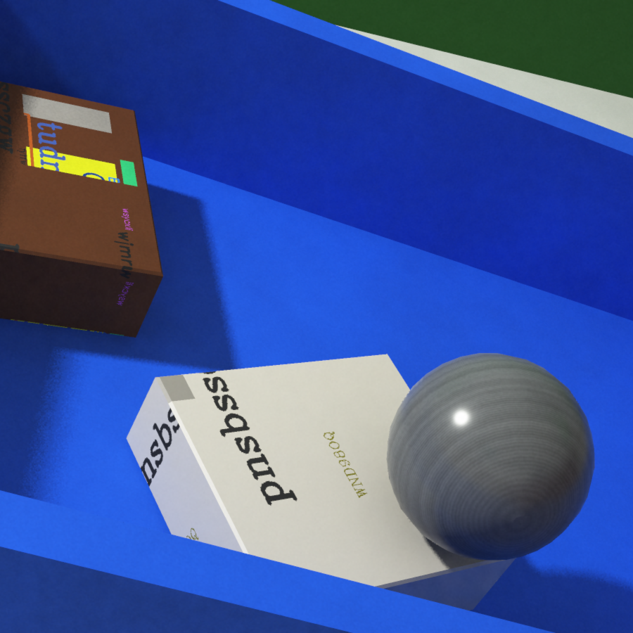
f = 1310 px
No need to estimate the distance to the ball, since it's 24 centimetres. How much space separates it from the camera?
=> 24 centimetres
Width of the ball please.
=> 4 centimetres
